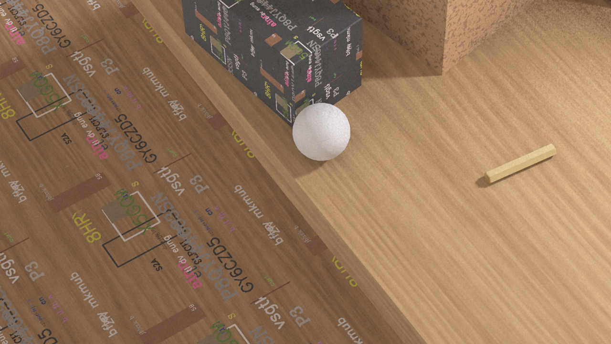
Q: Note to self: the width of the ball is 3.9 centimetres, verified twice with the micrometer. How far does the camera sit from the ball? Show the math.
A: Real span ≈ 3.9 cm, as given
Endpoints: (292, 131), (350, 131)
Span in the image = 350 - 292 = 58 px
Focal length ≈ 1590 px
Distance = focal length × real span / span in the image = 1590 × 3.9 / 58 = 106.9 cm
